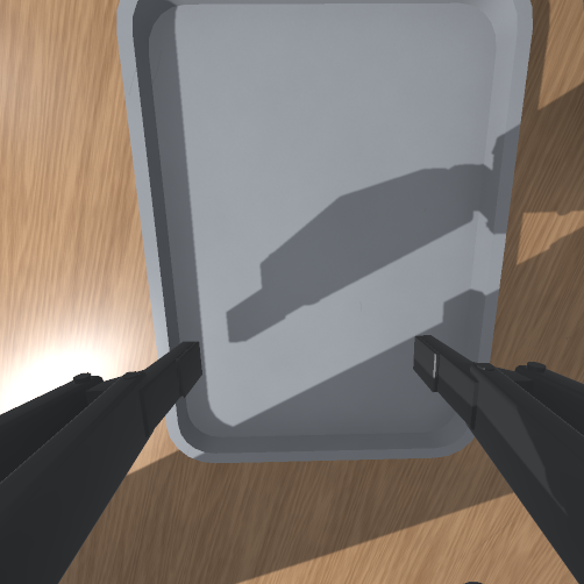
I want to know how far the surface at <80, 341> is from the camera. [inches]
5.8 inches
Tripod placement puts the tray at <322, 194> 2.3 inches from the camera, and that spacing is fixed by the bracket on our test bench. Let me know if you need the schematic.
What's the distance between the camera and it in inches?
2.3 inches
